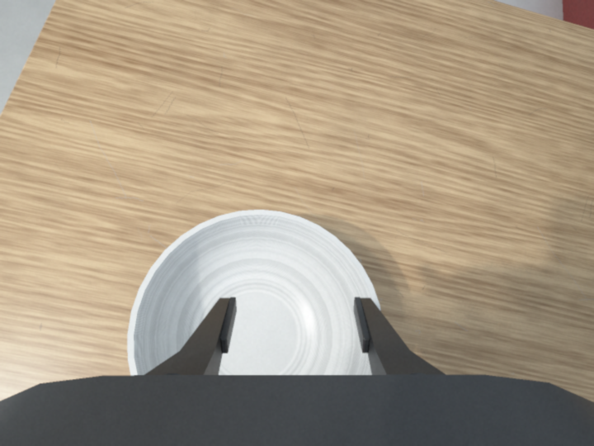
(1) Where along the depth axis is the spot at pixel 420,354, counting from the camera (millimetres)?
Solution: 286
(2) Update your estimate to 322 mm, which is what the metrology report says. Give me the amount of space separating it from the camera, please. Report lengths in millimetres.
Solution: 322
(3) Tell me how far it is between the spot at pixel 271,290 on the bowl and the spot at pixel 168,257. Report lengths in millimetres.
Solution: 87
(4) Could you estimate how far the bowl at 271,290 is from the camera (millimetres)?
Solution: 313
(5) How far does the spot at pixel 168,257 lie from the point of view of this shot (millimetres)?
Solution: 257
